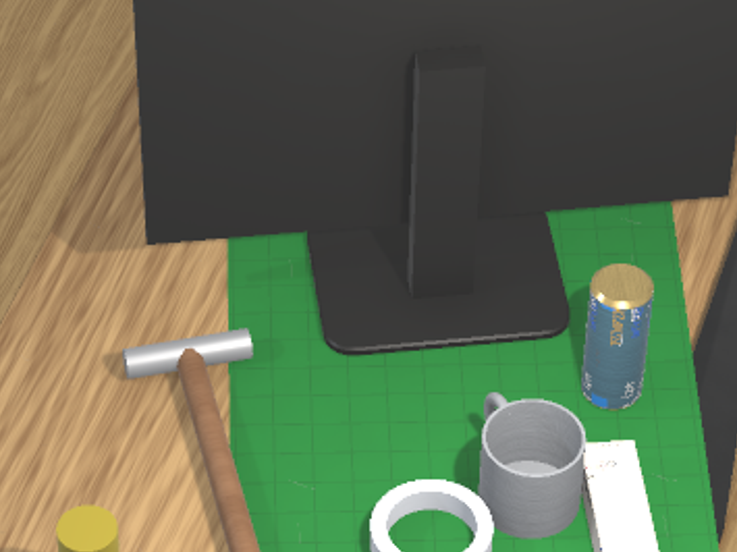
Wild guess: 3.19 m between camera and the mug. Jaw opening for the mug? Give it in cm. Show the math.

Distance: about 268.9 cm
Opposite edges: (480, 463), (581, 470)
Span in the image = sqrt((581 - 480)^2 + (470 - 463)^2) = 101 px
Focal length: about 3260 px
True span = distance * span in the image / focal length = 268.9 * 101 / 3260 = 8.3 cm
